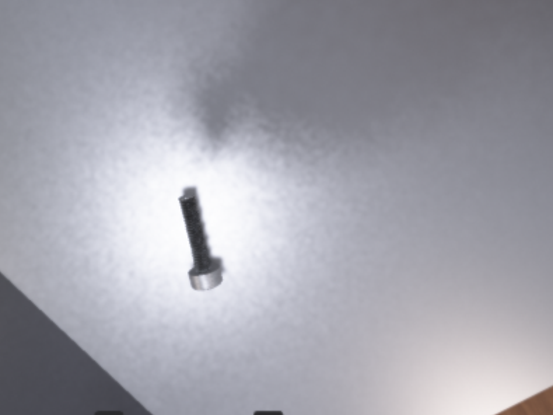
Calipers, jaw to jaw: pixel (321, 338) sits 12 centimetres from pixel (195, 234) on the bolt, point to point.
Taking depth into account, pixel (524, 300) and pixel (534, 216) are 5.9 centimetres apart.
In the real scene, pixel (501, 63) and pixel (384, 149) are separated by 8 centimetres, point to point.
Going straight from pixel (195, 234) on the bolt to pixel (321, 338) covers 12 centimetres.
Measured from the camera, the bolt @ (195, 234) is 32.5 centimetres away.
